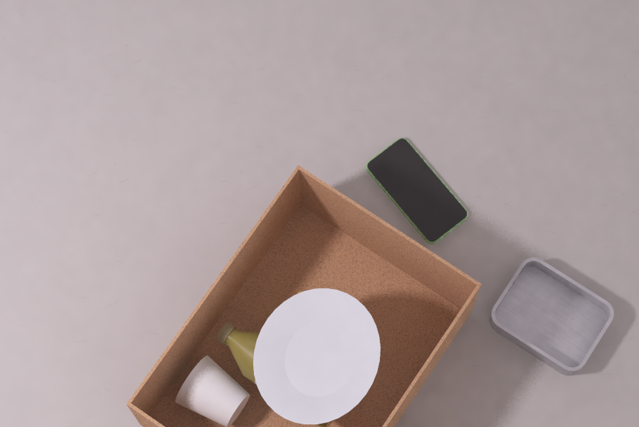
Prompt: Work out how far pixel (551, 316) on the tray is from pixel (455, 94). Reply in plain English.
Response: Roughly 37 cm in a straight line.

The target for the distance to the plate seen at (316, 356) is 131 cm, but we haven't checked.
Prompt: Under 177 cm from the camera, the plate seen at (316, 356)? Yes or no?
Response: No.

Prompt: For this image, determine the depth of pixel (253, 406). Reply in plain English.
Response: The camera is 230 cm from pixel (253, 406).

